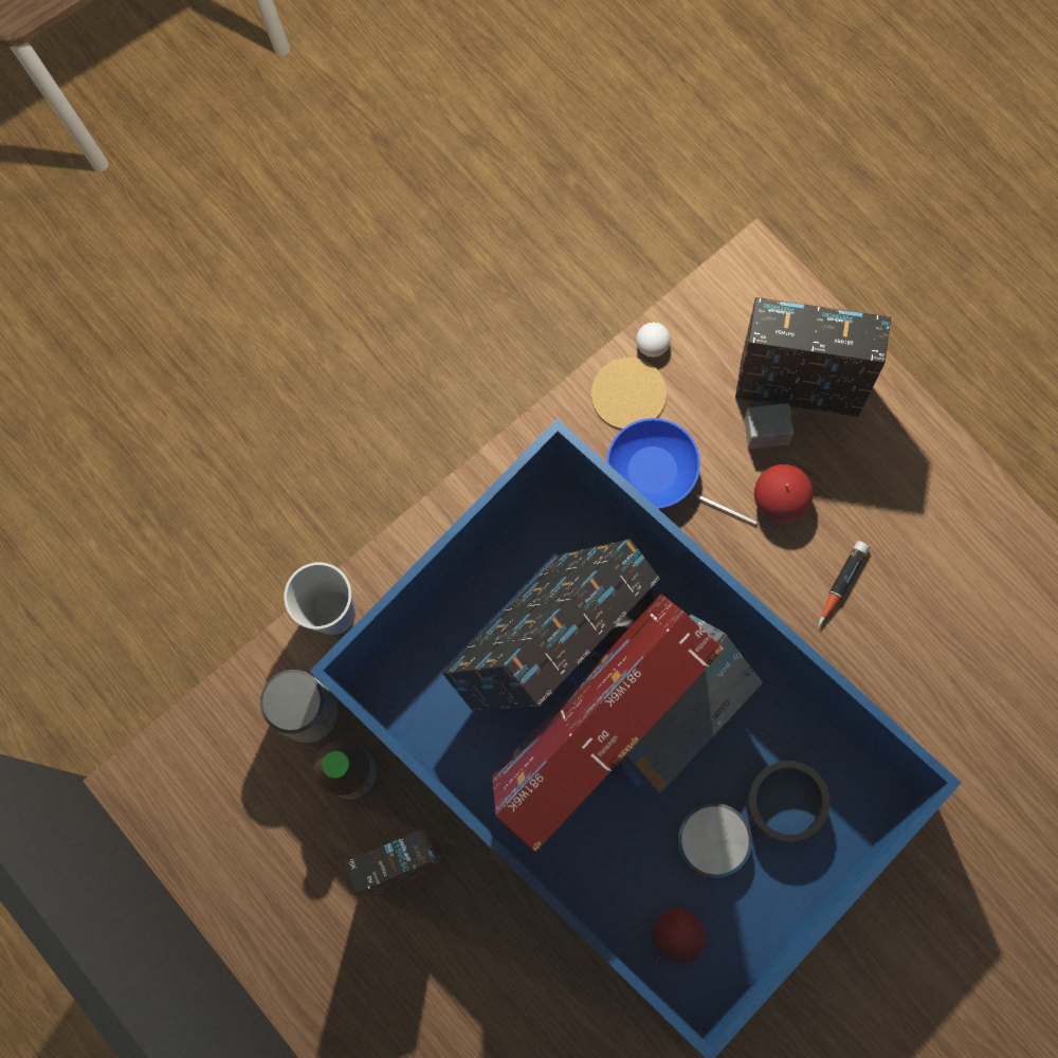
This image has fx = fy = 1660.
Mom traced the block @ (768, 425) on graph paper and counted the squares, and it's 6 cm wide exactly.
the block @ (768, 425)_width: 6 cm
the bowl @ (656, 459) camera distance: 220 cm
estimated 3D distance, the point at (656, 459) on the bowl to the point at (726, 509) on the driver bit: 11 cm
